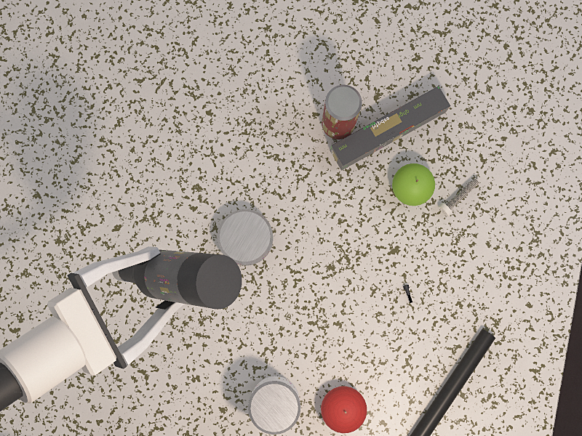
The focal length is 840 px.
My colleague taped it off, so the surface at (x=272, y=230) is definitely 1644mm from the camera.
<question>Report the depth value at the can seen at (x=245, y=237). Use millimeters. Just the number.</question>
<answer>1598</answer>
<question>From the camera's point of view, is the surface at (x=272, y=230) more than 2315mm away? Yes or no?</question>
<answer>no</answer>
